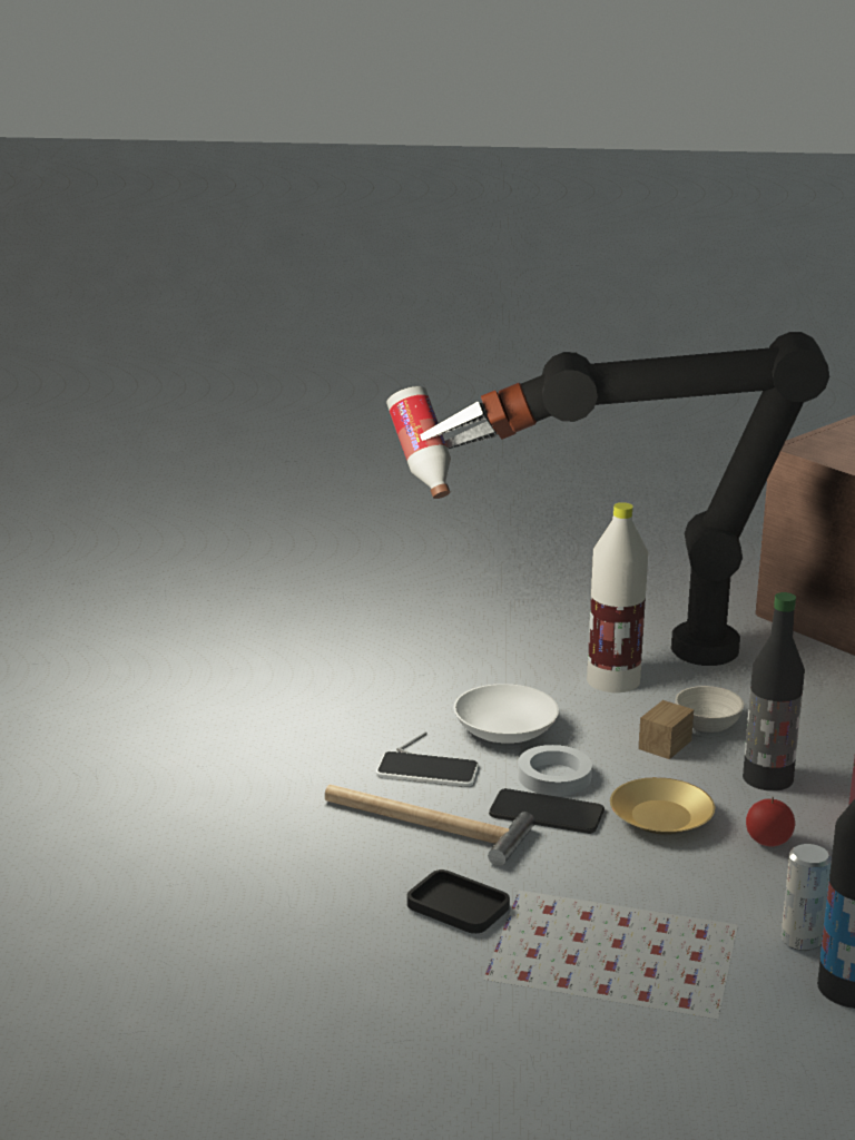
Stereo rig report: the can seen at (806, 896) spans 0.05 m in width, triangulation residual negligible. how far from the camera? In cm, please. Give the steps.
Real size = 5.0 cm, as given
Edges: (784, 895), (827, 899)
Apparent size = √((827 − 784)² + (899 − 895)²) = 43 px
Focal length ≈ 1940 px
Depth = focal length × real size ÷ apparent size = 1940 × 5.0 ÷ 43 = 225.6 cm
